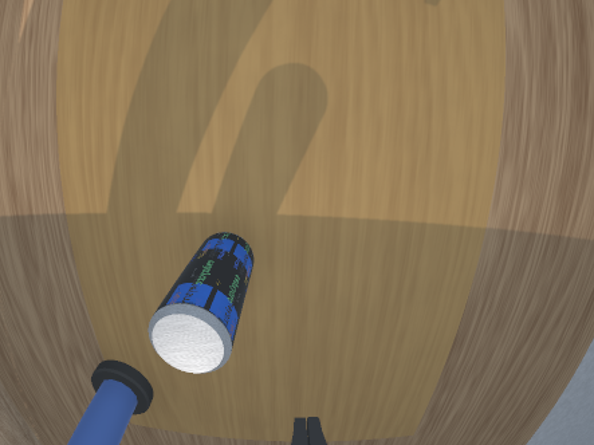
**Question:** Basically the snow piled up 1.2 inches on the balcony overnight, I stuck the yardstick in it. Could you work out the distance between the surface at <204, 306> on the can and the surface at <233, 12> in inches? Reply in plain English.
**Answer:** About 9.4 inches apart.

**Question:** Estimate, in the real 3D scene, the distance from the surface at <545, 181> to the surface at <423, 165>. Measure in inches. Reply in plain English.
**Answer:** It's about 6.2 inches.

